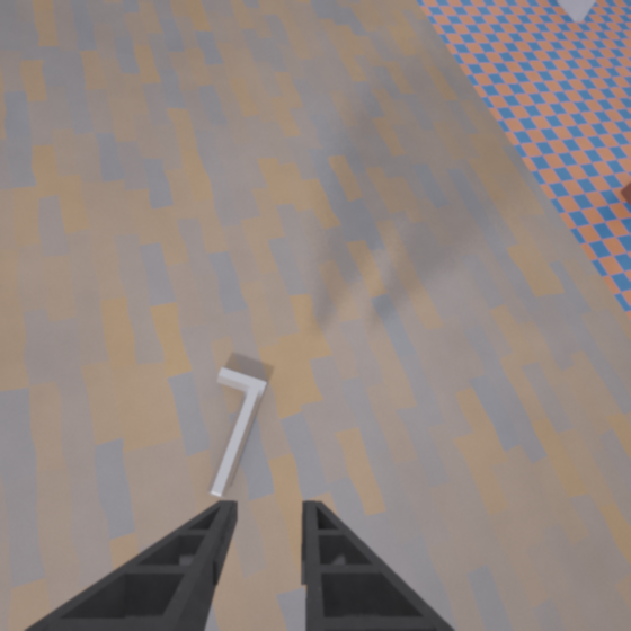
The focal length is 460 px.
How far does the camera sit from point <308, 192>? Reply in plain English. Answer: The camera is 11.1 in from point <308, 192>.
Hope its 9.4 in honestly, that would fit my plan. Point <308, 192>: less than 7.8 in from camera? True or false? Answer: false
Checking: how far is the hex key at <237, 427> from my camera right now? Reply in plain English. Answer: Roughly 8 in from the viewpoint.
